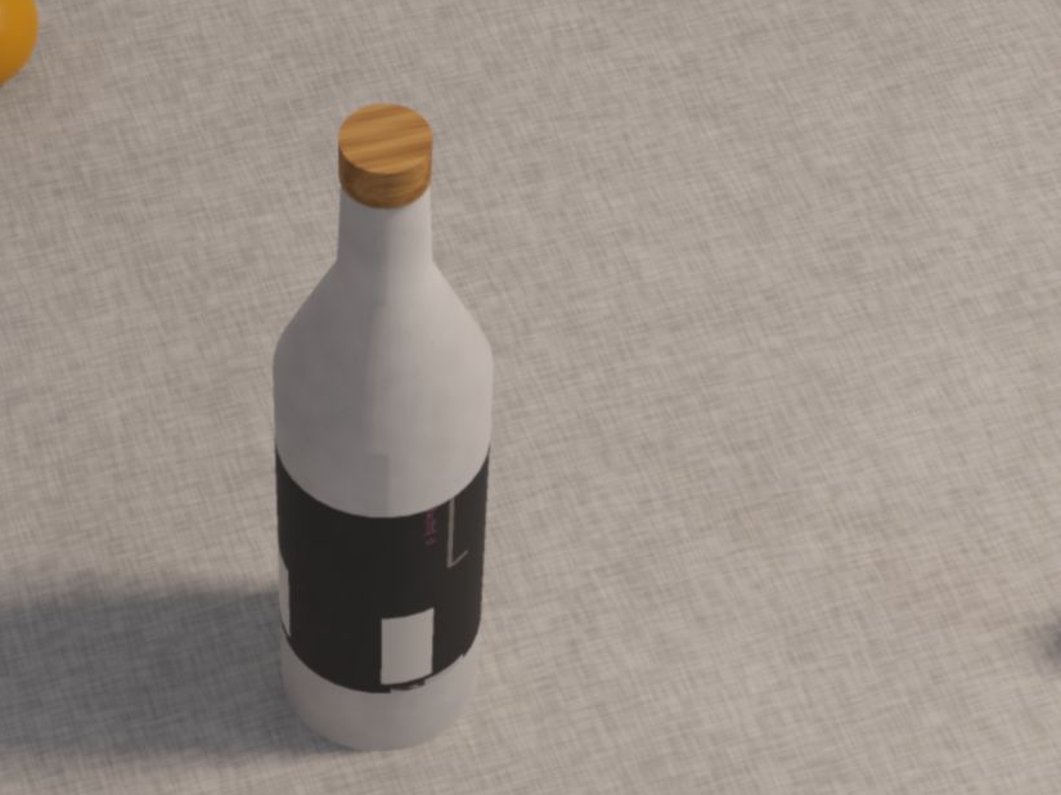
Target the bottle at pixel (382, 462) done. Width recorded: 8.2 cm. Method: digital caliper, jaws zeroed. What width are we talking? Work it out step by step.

True span ≈ 8.2 cm (from the question)
There's nothing to calculate: the width is 8.2 cm.
